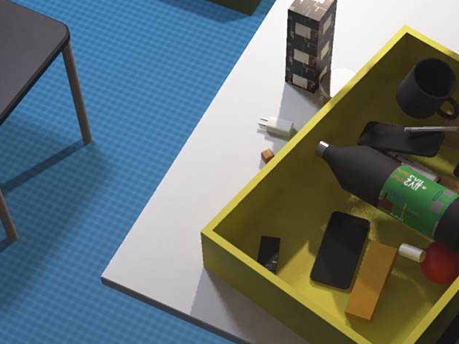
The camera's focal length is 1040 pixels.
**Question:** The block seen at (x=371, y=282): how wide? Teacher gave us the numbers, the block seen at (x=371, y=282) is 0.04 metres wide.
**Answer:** 0.04 metres

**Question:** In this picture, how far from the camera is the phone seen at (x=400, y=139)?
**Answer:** 1.57 metres

